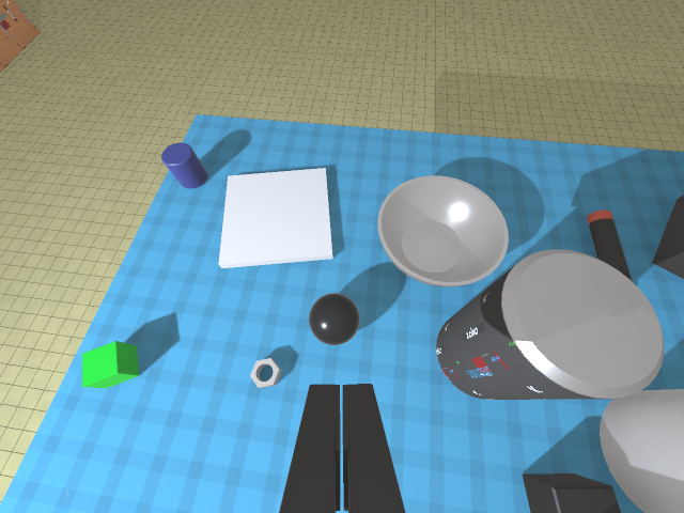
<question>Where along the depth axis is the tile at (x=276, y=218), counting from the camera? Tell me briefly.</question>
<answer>The camera is separated from the tile at (x=276, y=218) by 288 mm.</answer>
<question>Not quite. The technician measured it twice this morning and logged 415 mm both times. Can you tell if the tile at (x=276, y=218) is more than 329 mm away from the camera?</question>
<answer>Yes.</answer>
